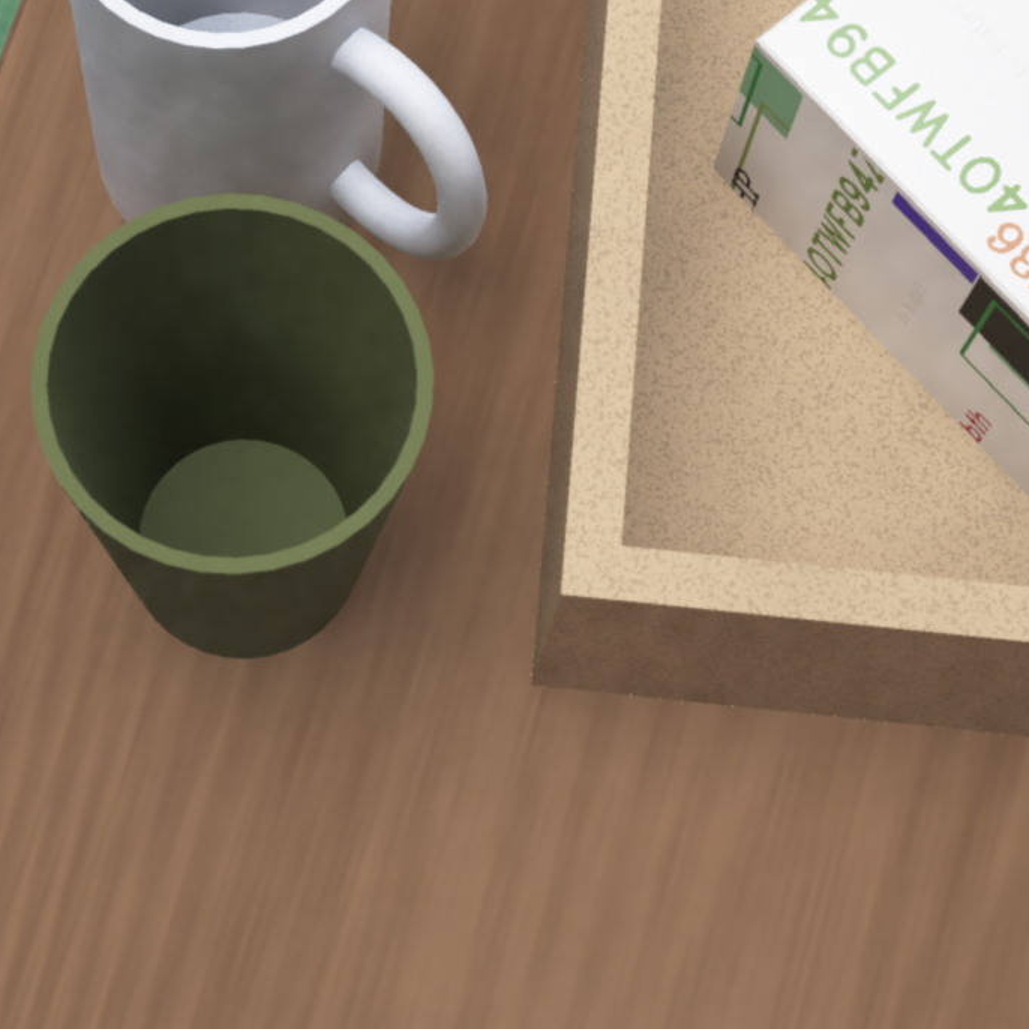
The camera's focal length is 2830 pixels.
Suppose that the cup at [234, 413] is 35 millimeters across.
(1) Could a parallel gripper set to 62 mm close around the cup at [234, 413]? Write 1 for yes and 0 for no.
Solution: 1
